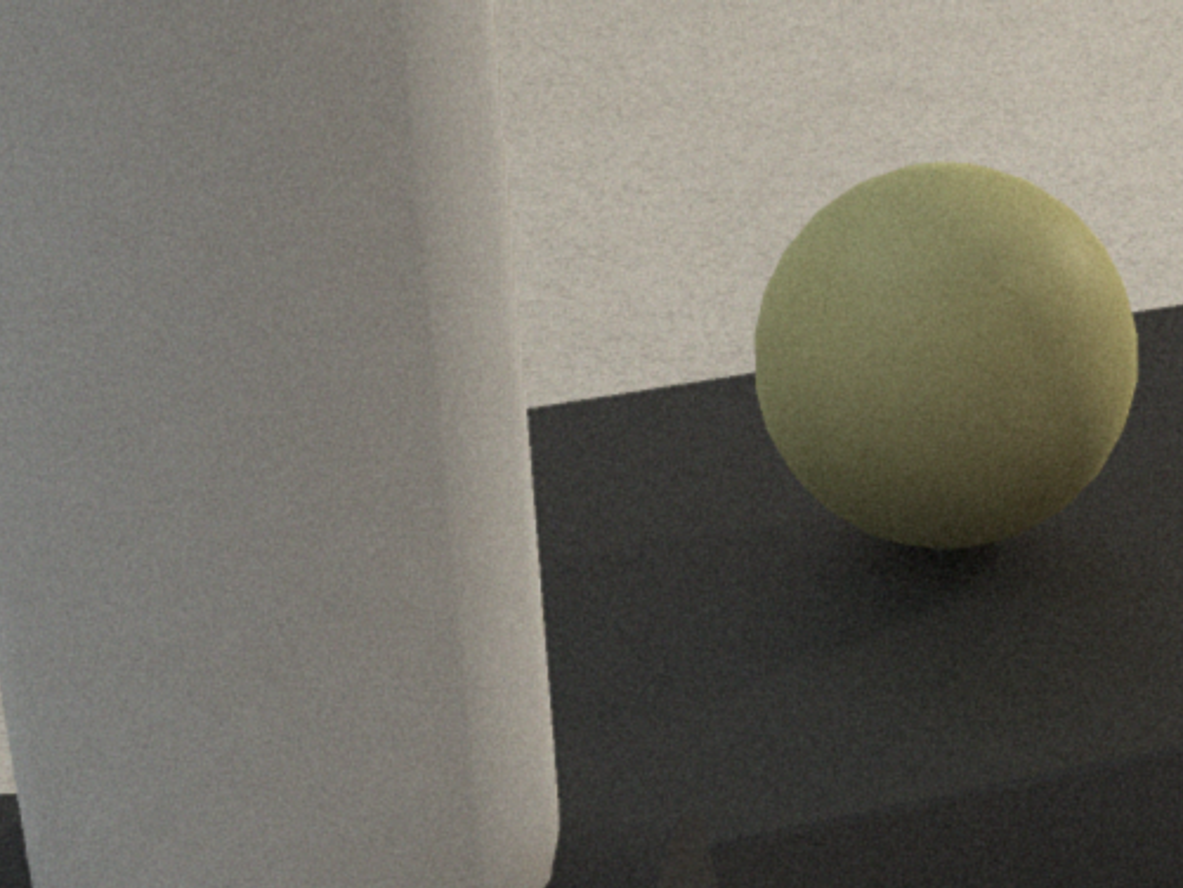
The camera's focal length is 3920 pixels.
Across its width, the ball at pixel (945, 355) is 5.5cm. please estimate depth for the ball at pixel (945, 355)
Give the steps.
Actual size = 5.5 cm (from the question)
Edge pixels: (756, 356), (1136, 356)
Size in the image = 1136 − 756 = 380 px
Depth = focal length × actual size ÷ size in the image = 3920 × 5.5 ÷ 380 = 56.7 cm
